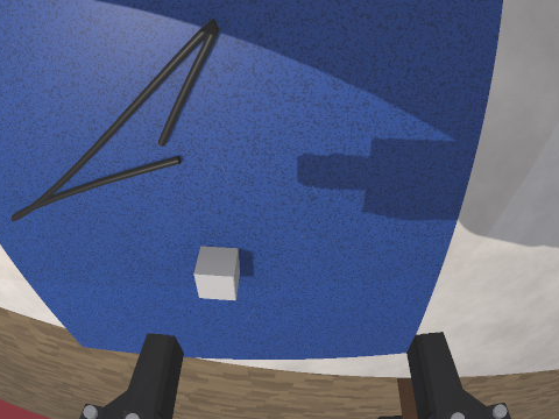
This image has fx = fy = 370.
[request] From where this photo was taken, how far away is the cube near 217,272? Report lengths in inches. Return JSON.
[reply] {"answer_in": 10}
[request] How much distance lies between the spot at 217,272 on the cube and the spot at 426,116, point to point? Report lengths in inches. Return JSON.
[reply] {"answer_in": 6.8}
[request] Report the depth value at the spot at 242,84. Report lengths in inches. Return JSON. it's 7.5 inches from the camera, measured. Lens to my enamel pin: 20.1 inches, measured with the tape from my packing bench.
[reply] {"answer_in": 7.5}
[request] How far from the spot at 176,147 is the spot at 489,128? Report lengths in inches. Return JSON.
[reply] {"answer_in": 7.7}
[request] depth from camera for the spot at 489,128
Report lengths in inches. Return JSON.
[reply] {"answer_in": 7.8}
